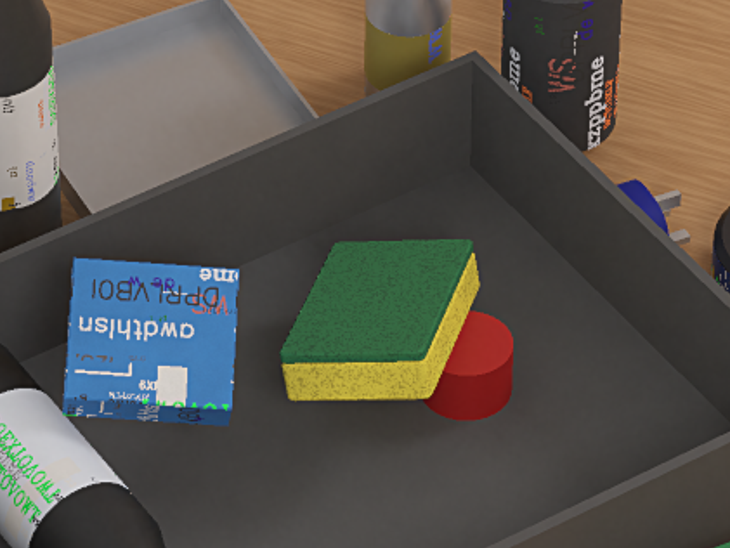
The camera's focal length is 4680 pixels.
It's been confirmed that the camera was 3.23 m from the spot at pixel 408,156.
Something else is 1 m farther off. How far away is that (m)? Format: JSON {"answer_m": 4.23}
